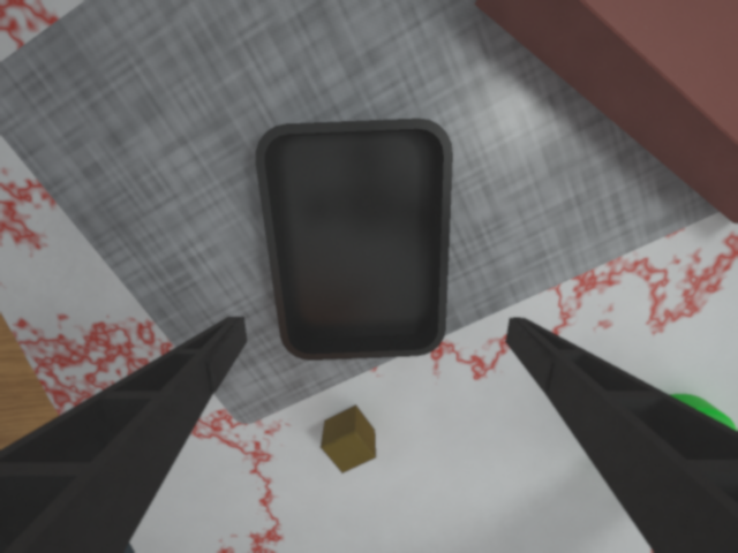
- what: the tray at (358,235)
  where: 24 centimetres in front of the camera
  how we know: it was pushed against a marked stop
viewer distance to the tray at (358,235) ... 24 centimetres.
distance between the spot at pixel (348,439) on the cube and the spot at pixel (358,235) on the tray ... 15.6 centimetres.
